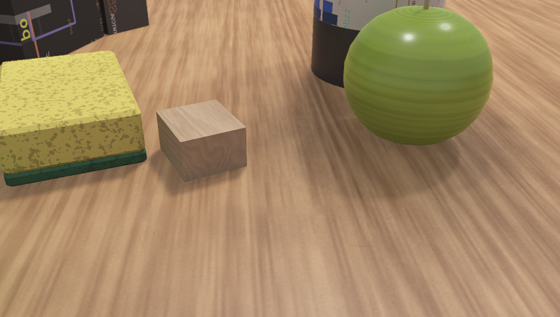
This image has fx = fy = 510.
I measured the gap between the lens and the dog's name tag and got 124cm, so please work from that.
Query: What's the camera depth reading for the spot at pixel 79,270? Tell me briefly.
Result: Somewhere near 18.8cm.
